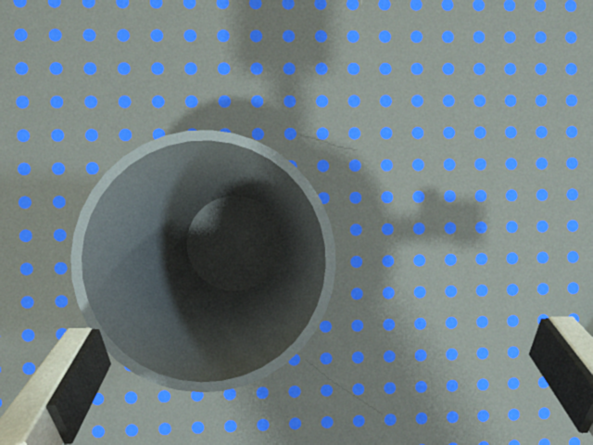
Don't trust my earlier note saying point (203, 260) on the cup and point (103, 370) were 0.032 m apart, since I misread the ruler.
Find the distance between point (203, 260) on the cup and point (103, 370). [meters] roughly 0.103 m
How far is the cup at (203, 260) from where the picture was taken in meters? 0.206 m, roughly.
